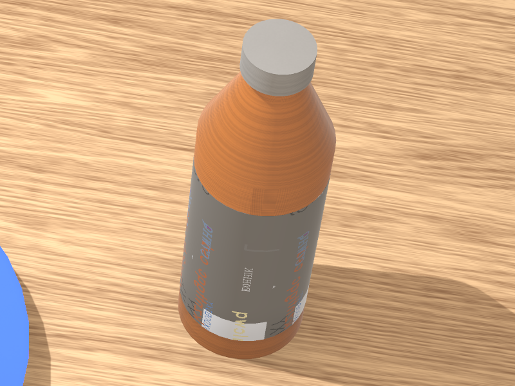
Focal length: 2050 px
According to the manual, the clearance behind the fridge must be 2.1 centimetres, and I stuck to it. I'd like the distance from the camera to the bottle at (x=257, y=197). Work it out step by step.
Real size ≈ 5.7 cm
Opposite edges: (191, 179), (325, 198)
Size in pixels = √((325 - 191)² + (198 - 179)²) = 135 px
Depth = focal length · real size / size in pixels = 2050 · 5.7 / 135 = 86.6 cm
